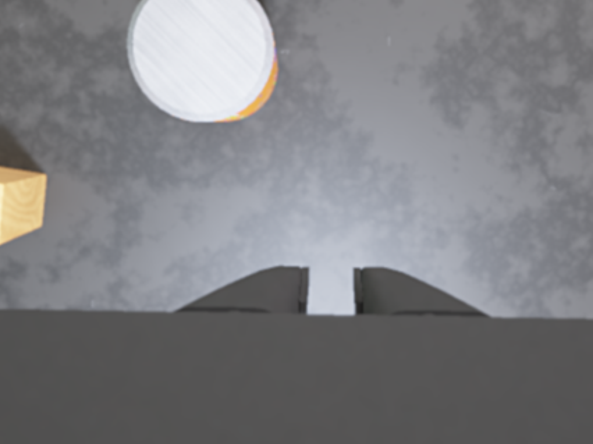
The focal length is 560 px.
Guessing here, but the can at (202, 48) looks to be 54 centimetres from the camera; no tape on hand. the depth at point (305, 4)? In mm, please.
That's 379 mm.

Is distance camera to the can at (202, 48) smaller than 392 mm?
Yes.

